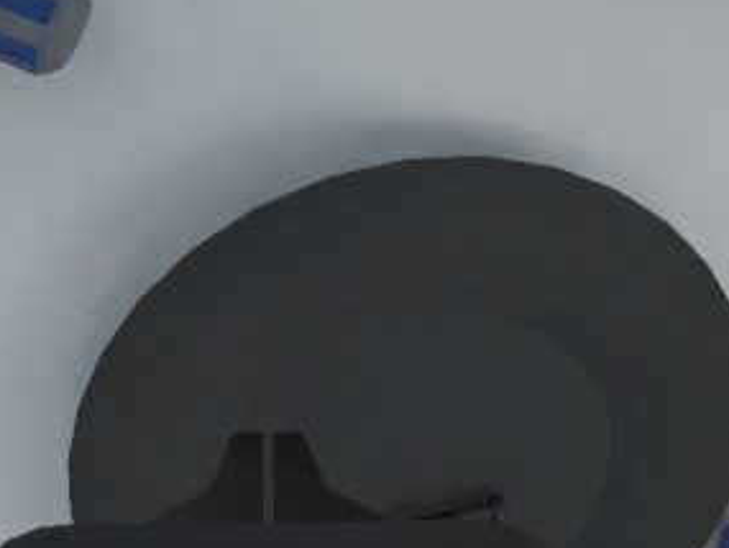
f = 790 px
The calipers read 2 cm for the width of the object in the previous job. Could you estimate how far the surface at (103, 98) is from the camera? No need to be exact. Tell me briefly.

Maybe 19 cm.

